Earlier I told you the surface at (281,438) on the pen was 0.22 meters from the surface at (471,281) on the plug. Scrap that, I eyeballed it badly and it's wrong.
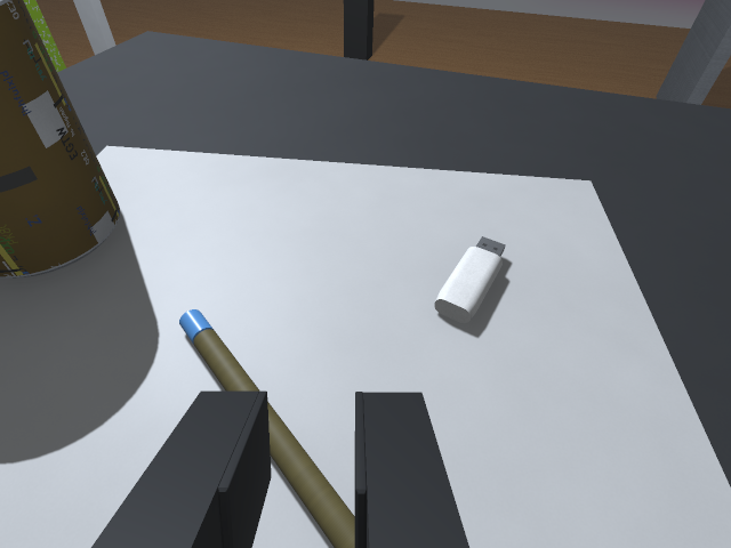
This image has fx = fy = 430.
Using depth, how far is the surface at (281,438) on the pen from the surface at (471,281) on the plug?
0.102 meters
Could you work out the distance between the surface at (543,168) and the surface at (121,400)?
0.26 meters
